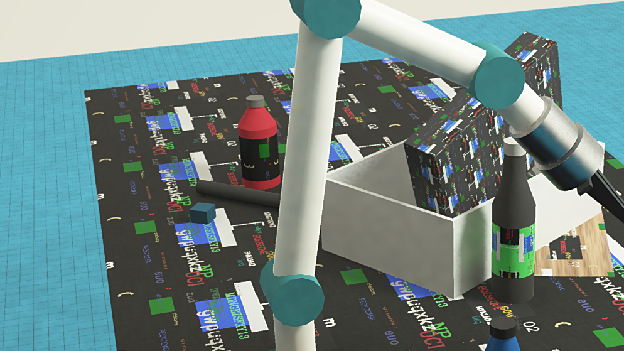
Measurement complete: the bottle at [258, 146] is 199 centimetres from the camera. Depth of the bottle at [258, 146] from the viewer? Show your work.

Depth ~ 199.0 cm (given)
There's nothing to calculate: the depth is 199.0 cm.
